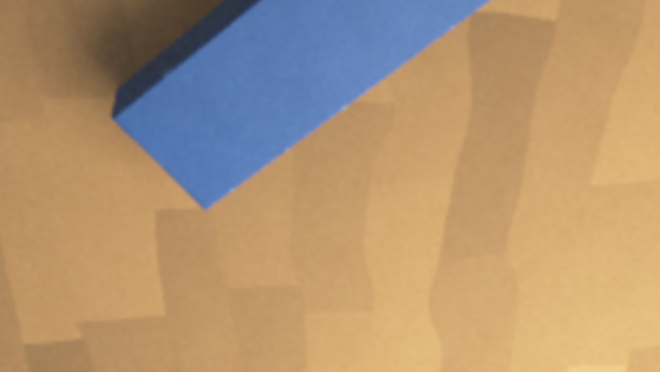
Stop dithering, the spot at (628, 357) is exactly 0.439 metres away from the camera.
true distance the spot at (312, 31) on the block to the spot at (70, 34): 0.087 metres
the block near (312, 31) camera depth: 0.322 metres
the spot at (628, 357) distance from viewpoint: 0.439 metres
